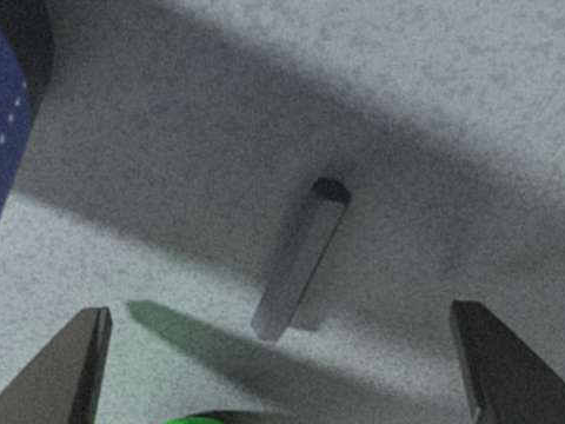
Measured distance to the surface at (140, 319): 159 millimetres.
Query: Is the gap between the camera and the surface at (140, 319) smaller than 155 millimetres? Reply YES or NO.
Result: NO
